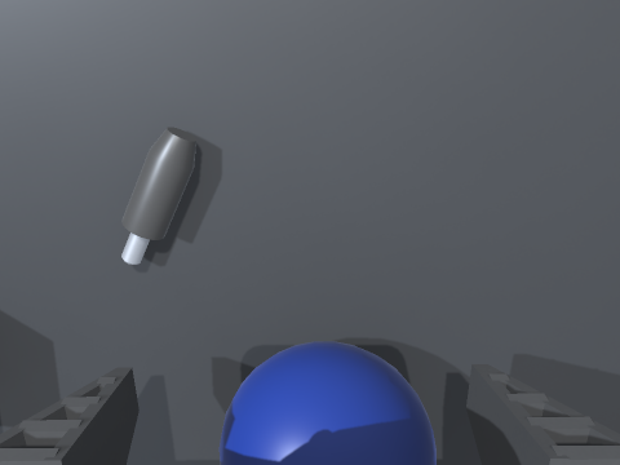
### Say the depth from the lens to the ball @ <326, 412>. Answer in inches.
Approximately 5 inches.

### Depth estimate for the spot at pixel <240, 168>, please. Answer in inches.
Approximately 5.9 inches.

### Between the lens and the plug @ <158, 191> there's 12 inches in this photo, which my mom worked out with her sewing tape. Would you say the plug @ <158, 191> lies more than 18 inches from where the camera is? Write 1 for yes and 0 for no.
0

